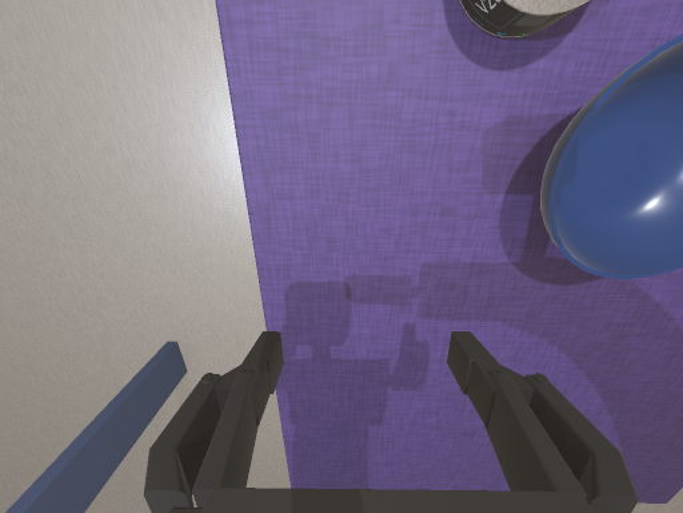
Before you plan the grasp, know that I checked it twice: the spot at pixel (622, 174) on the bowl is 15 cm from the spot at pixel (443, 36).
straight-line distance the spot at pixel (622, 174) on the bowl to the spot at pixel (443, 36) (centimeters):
15
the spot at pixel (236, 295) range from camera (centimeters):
118.2
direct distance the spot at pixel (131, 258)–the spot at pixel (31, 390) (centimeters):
129.3
